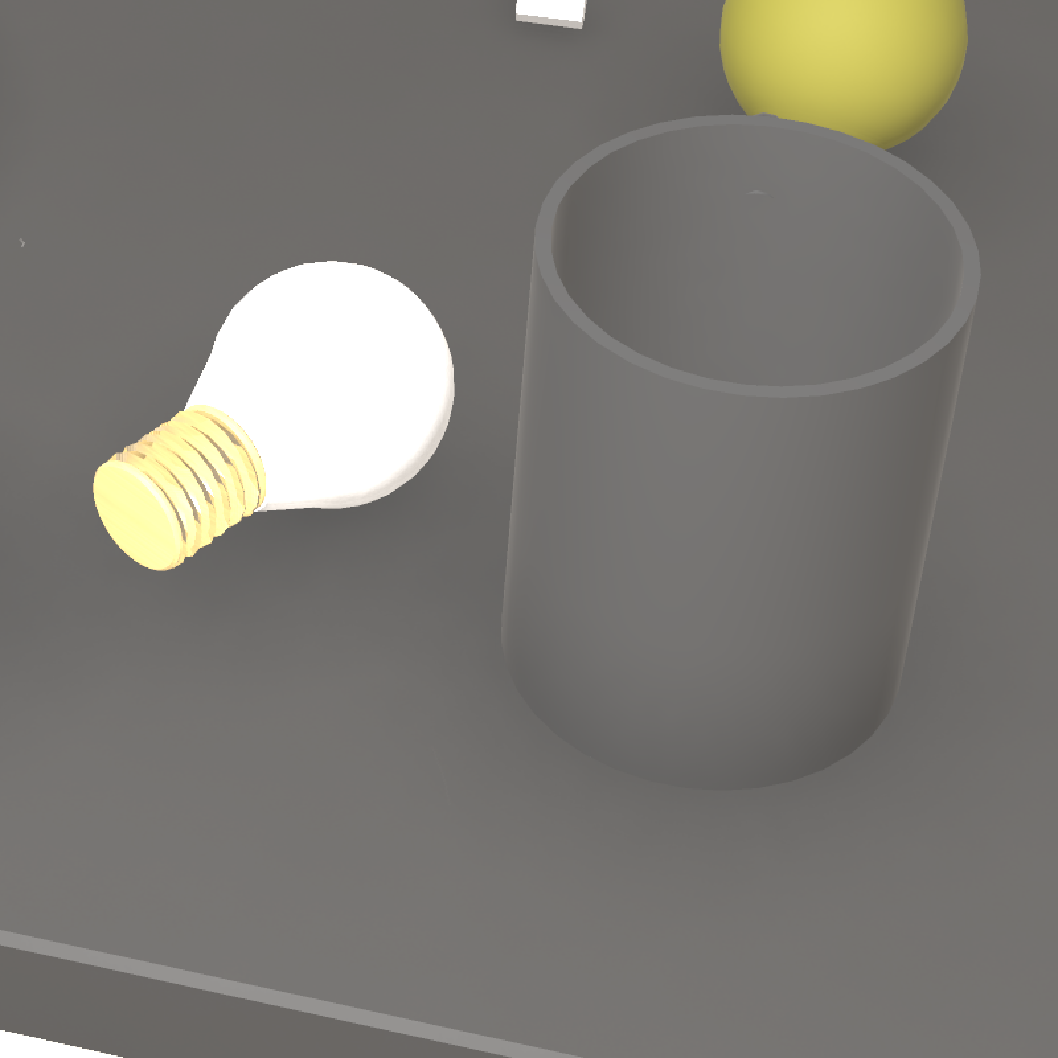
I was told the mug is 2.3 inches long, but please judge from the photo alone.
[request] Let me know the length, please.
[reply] 5.1 inches end to end.
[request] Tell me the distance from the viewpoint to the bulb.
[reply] The bulb sits about 28.2 inches away.
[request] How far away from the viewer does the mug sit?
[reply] About 25.3 inches.
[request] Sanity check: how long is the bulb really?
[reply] Roughly 2.9 inches at its longest.
